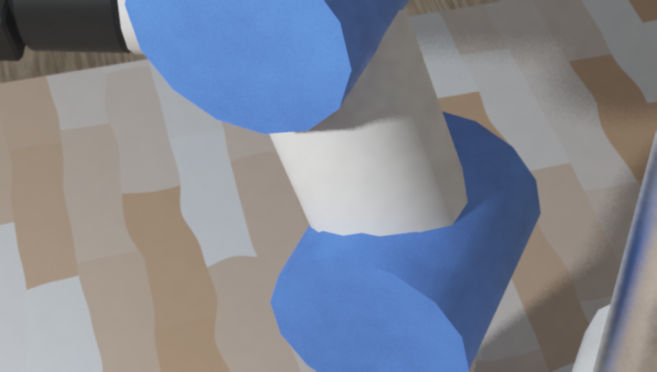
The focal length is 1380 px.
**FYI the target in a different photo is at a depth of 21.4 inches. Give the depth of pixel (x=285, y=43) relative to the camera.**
16.5 inches

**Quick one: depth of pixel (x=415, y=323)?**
19 inches

